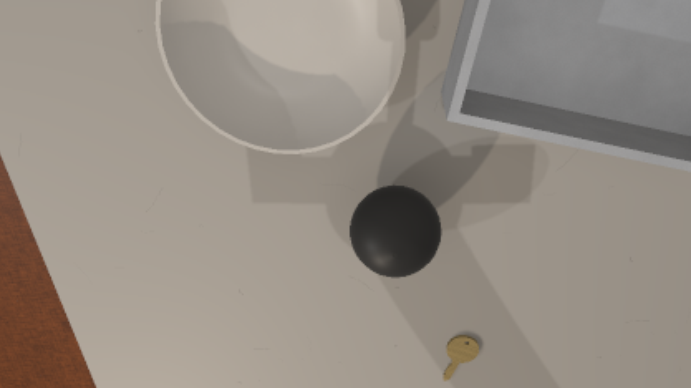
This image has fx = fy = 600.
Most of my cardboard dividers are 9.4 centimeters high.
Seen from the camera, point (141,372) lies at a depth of 56.4 centimeters.
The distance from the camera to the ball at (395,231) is 40.3 centimeters.
